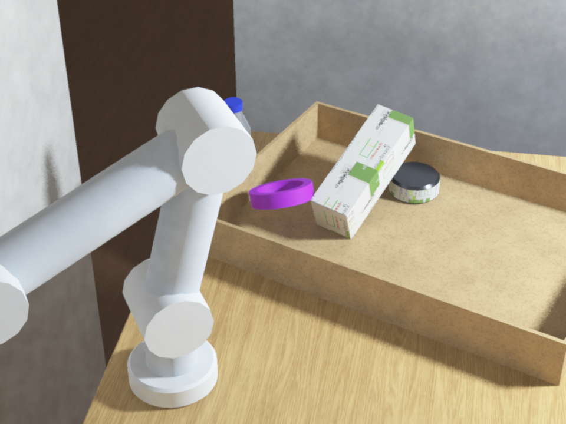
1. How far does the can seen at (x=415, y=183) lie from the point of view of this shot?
1.82m
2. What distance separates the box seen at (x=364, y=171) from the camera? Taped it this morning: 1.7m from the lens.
1.7m
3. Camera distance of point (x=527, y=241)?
1.71m
